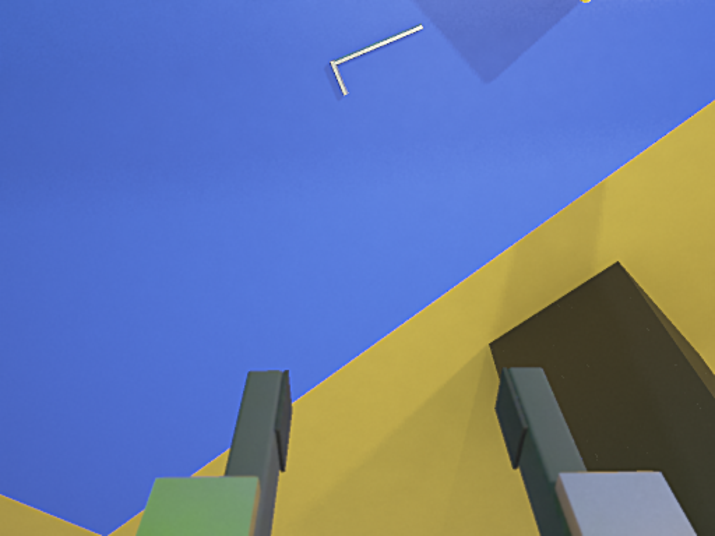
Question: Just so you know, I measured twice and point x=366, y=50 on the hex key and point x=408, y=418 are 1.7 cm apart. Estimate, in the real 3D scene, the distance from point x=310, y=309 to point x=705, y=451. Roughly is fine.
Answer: 0.96 m

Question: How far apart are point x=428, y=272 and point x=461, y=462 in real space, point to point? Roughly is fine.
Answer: 1.76 m

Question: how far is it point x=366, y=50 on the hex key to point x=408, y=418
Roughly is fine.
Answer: That 1.7 cm doesn't fit this picture. I'd estimate 1.68 m.

